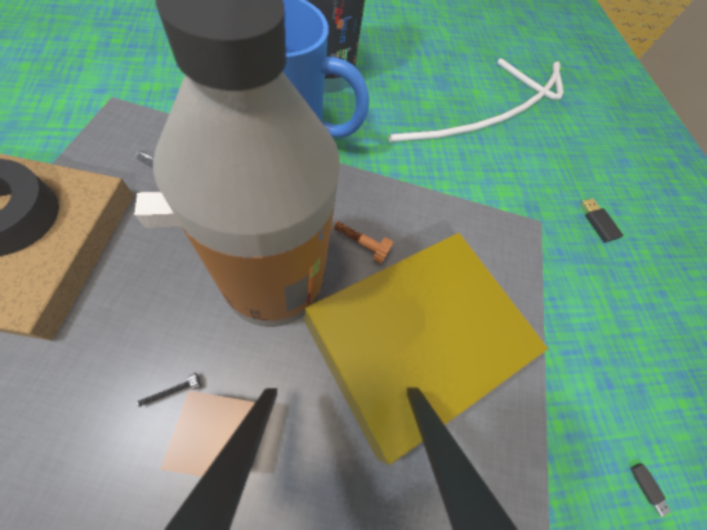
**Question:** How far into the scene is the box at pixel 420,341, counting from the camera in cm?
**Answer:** 19.9

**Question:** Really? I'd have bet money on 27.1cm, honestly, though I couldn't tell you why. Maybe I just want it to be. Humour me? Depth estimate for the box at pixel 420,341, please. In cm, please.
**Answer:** 19.9

